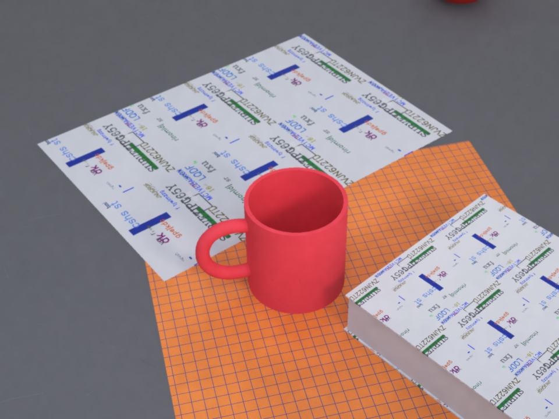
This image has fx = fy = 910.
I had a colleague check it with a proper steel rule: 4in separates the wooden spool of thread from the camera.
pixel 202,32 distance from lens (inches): 36.8
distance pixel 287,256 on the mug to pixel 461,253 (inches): 4.9
